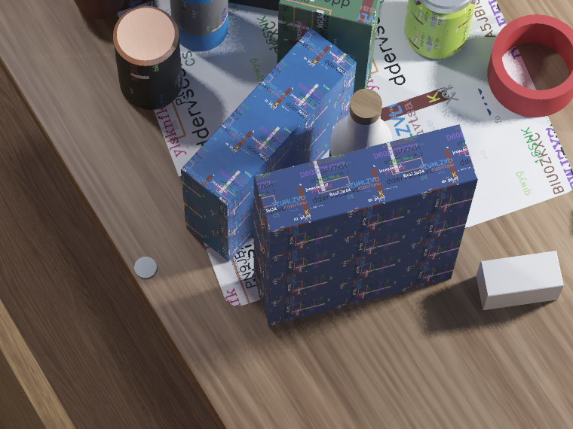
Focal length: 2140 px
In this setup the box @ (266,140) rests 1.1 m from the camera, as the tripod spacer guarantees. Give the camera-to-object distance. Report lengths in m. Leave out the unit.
1.1
